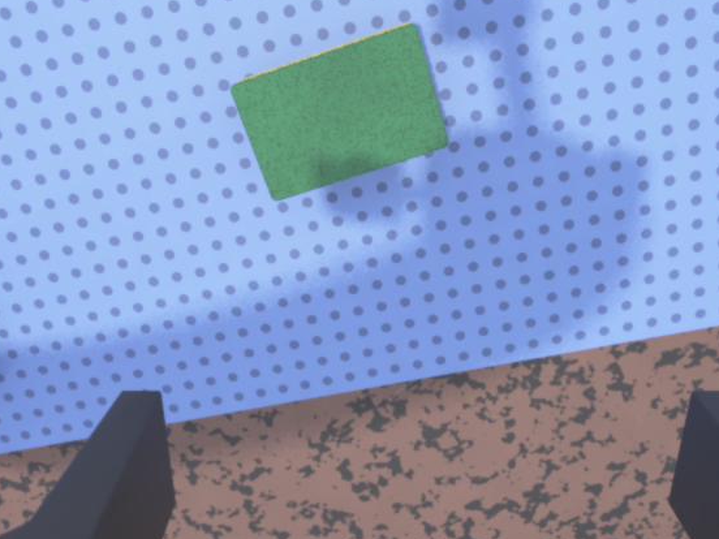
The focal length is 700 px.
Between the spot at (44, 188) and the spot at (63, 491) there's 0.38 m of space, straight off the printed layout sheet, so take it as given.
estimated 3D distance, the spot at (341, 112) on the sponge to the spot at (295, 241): 0.099 m
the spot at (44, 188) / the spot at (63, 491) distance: 0.38 m
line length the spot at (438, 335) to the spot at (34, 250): 0.271 m
